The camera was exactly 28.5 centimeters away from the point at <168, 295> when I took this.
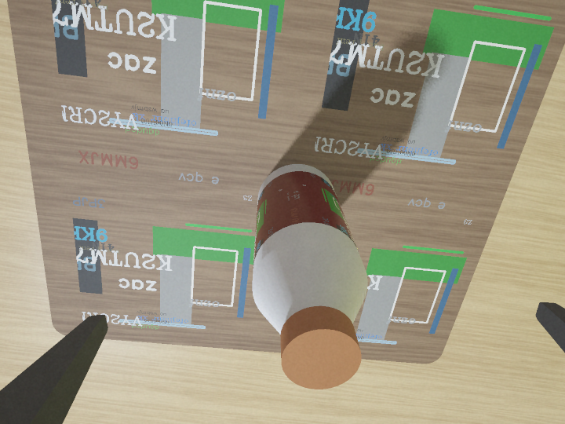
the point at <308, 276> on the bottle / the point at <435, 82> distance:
14.7 centimeters
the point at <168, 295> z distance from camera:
28.5 centimeters
